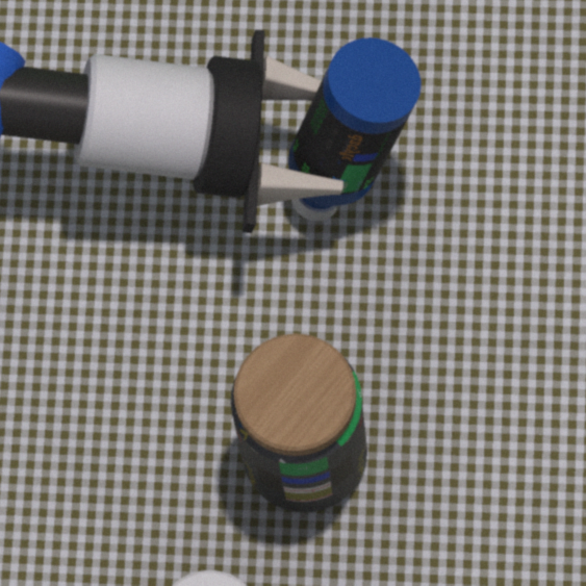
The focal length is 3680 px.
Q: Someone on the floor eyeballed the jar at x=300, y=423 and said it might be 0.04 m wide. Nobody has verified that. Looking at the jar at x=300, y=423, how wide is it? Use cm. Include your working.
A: Distance: about 212.7 cm
Edge pixels: (235, 430), (364, 416)
Size in the image = sqrt((364 - 235)^2 + (430 - 416)^2) = 130 px
True size = distance * size in the image / focal length = 212.7 * 130 / 3680 = 7.5 cm
